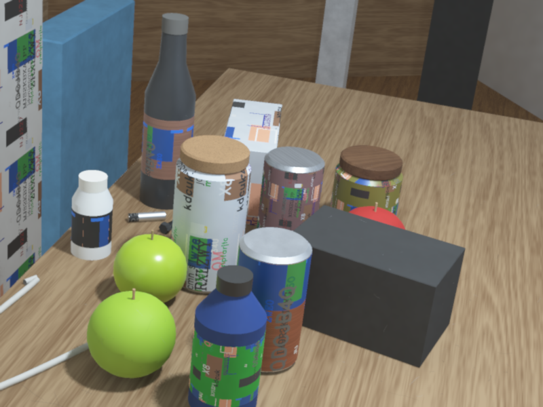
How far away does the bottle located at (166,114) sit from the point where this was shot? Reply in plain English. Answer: The distance between the lens and the bottle located at (166,114) is 114.5 cm.
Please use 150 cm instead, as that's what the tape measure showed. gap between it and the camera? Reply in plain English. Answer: Measured from the camera, the bottle located at (166,114) is 150 cm away.
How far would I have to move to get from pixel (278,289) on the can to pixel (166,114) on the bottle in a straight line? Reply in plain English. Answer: Measured point to point, pixel (278,289) on the can and pixel (166,114) on the bottle are 46.1 cm apart.
